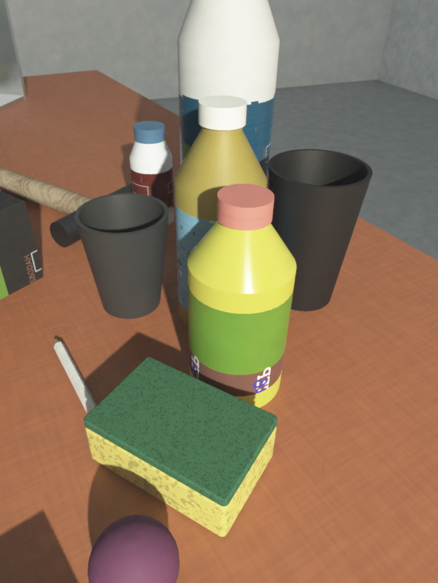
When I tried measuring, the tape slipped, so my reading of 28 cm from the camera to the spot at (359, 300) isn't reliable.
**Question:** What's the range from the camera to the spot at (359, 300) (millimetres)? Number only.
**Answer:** 403

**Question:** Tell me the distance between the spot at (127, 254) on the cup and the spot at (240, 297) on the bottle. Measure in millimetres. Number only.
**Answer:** 116

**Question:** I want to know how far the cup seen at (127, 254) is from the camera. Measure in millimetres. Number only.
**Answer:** 331

